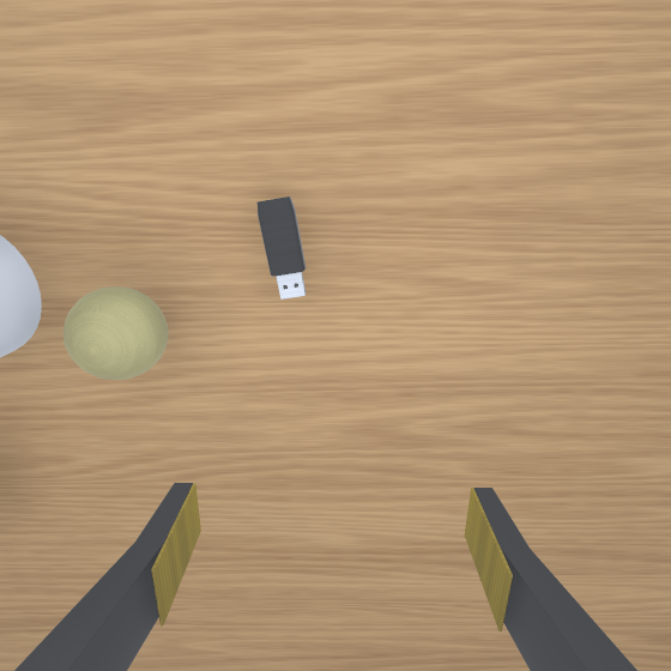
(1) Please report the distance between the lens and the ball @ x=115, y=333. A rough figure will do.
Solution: The scene depth at the ball @ x=115, y=333 is 18 cm.
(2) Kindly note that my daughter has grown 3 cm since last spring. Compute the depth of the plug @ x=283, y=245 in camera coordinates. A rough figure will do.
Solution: The range from the camera to the plug @ x=283, y=245 is 19 cm.
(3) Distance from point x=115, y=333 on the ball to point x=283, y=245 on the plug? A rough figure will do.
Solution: The vector from point x=283, y=245 on the plug to point x=115, y=333 on the ball has a length of 8 cm.
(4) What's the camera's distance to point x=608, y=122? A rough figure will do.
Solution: Seen from the camera, point x=608, y=122 lies at a depth of 18 cm.
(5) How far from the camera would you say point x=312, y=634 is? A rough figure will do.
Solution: The depth of point x=312, y=634 is 29 cm.
